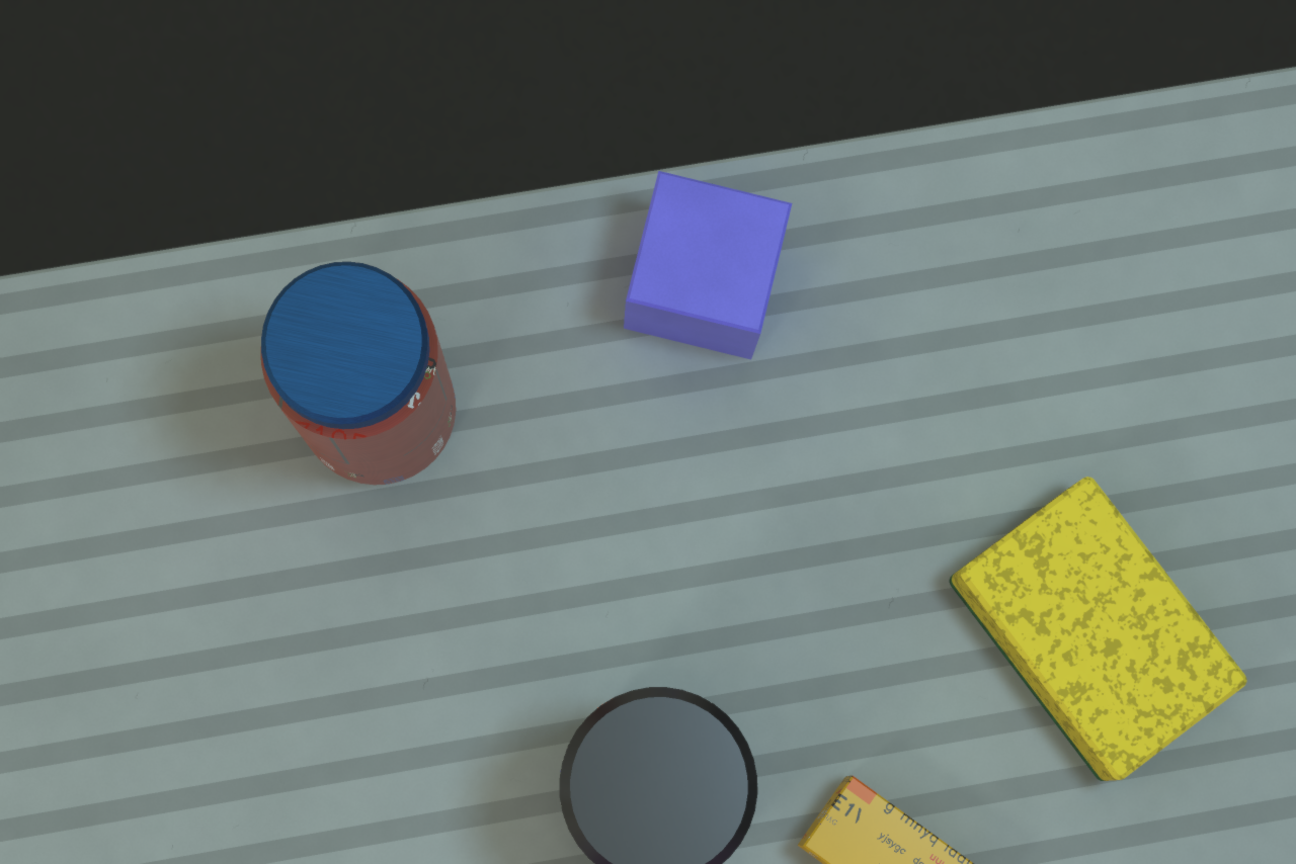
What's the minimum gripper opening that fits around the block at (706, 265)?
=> That'd be about 5.6 cm.
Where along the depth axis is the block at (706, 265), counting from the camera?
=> Looks like 94.6 cm.
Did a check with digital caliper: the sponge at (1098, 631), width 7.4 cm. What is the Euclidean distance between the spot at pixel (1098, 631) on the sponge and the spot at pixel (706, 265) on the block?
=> Straight line: 22.1 cm.
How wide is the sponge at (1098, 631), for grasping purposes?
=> 7.4 cm wide.
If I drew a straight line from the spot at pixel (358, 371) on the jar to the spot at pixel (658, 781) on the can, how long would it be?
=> It comes to 18.9 cm.
